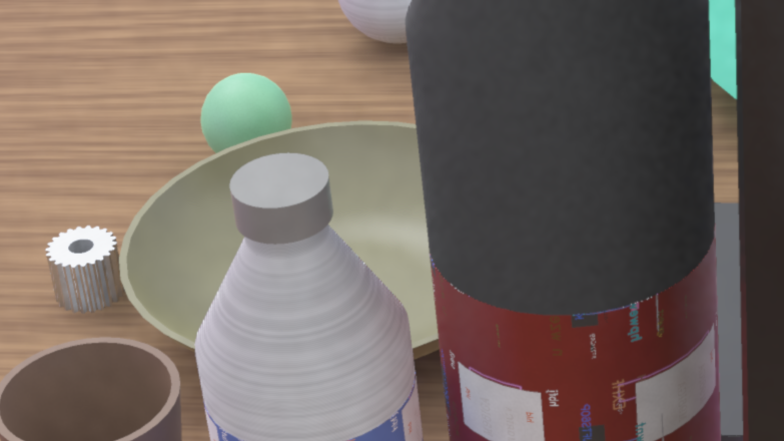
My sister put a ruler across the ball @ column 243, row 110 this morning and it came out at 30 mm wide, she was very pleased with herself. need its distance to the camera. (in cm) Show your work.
True size ≈ 3.0 cm (given)
Edge pixels: (201, 121), (284, 94)
Size in the image = √((284 - 201)² + (121 - 94)²) = 87 px
Focal length ≈ 2630 px
Distance = focal length × true size / size in the image = 2630 × 3.0 / 87 = 90.7 cm
